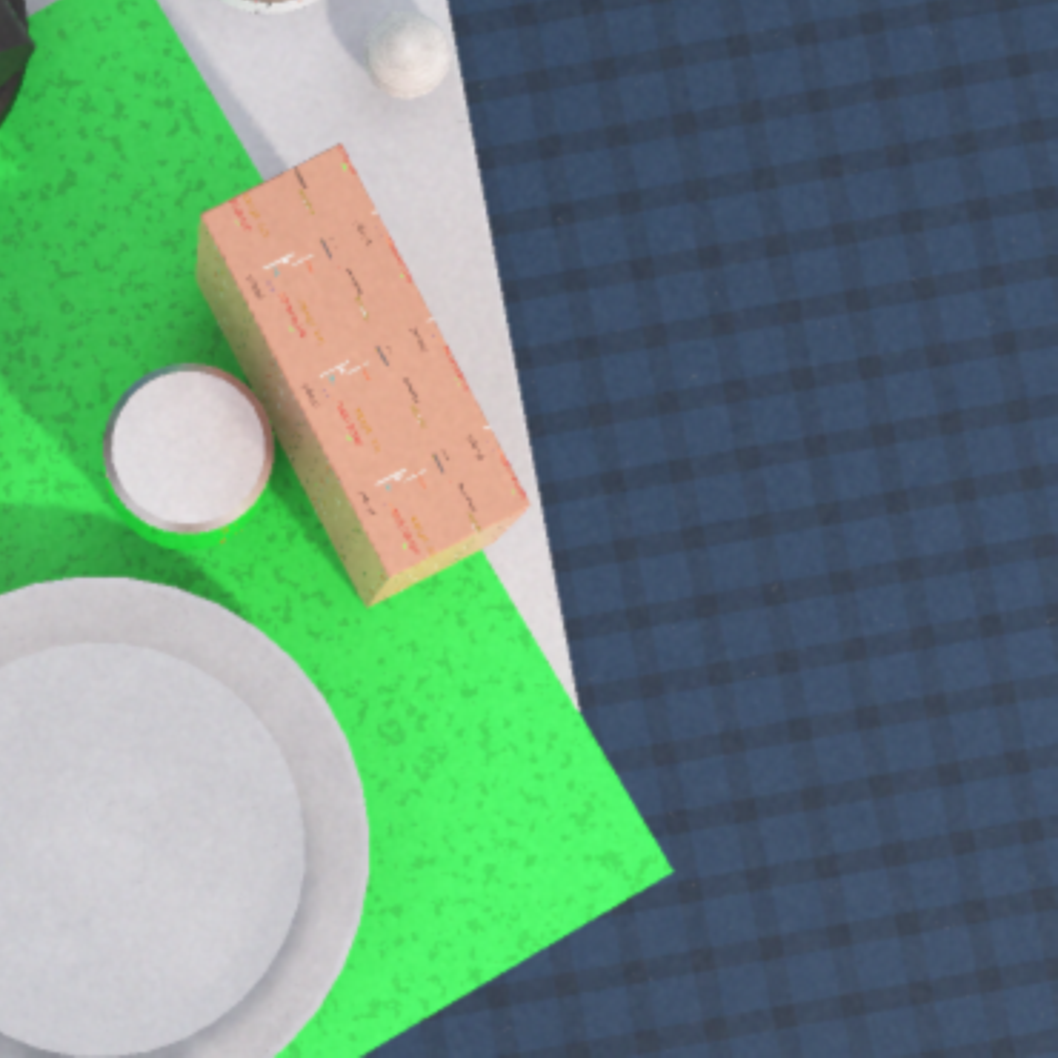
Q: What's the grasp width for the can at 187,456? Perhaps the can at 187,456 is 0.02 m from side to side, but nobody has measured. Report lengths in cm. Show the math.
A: Distance ~ 204.5 cm
Endpoints: (104, 457), (273, 457)
Span in the image = 273 - 104 = 169 px
Focal length ~ 4740 px
Physical span = distance * span in the image / focal length = 204.5 * 169 / 4740 = 7.3 cm
